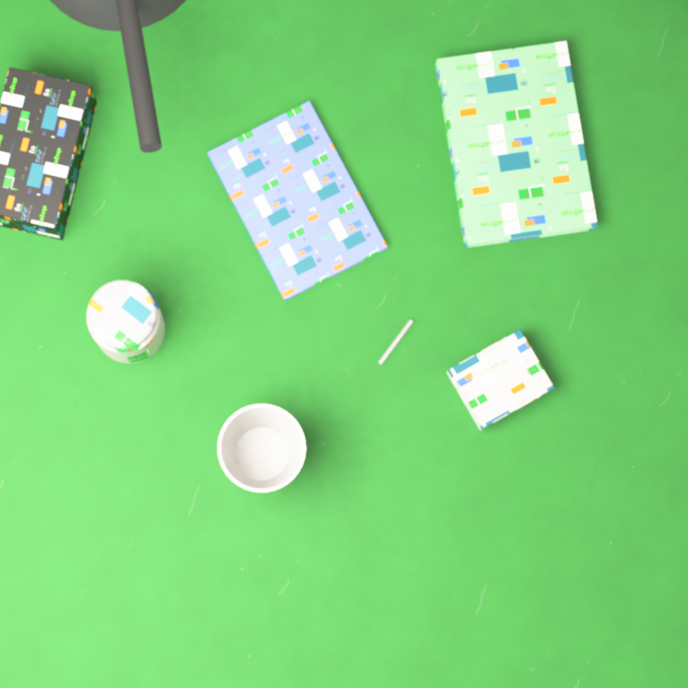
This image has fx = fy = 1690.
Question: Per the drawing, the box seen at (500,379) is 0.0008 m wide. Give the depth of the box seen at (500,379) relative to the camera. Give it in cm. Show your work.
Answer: 0.0008 m can't be right, so I'll go by the picture.
Actual span ≈ 8.8 cm
Edge pixels: (463, 400), (536, 359)
Apparent span = √((536 - 463)² + (400 - 359)²) = 84 px
Distance = focal length × actual span / apparent span = 1690 × 8.8 / 84 = 177.0 cm
